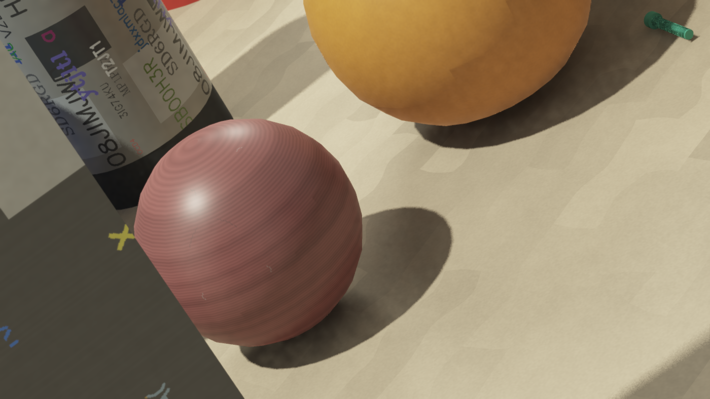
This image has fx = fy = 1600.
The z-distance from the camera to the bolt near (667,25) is 17.2 inches.
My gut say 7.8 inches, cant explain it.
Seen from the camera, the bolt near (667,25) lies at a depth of 17.2 inches.
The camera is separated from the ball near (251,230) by 14.6 inches.
